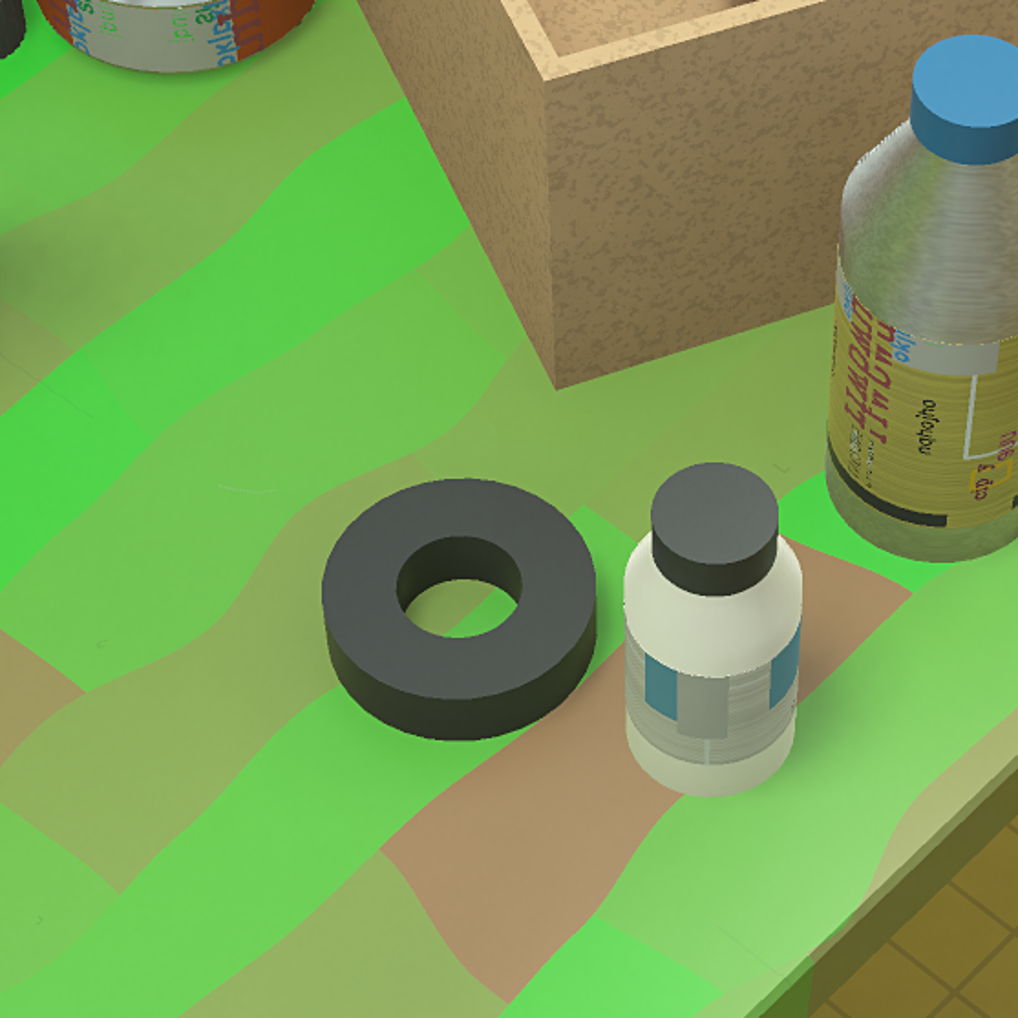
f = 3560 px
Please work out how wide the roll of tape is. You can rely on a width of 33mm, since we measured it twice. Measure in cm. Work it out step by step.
Real size ≈ 3.3 cm (as stated)
So the width is 3.3 cm.
